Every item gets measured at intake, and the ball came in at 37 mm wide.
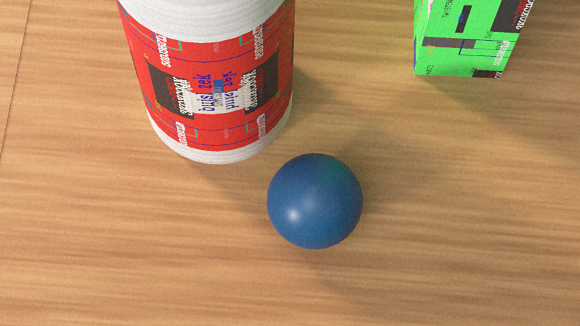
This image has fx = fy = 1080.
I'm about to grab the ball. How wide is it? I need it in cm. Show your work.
Actual size = 3.7 cm (your figure)
No estimate is needed, so the answer is 3.7 cm.
